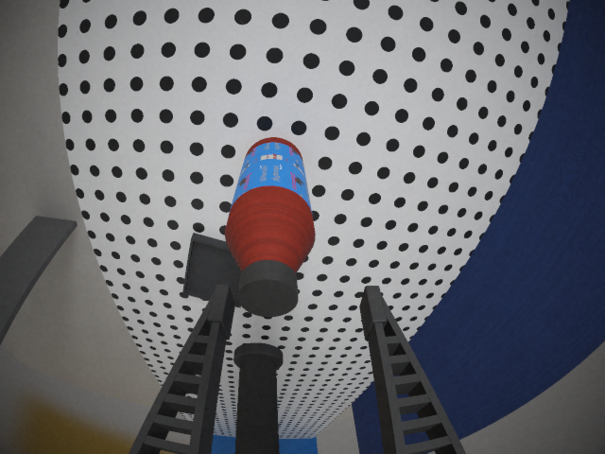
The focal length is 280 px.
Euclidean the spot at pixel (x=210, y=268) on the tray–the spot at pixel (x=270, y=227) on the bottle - 8.5 inches.
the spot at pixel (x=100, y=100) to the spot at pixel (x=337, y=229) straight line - 11.3 inches.
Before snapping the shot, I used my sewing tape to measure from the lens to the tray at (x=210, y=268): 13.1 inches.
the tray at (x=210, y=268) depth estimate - 13.1 inches.
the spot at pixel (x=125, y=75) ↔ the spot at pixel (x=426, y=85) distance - 11 inches.
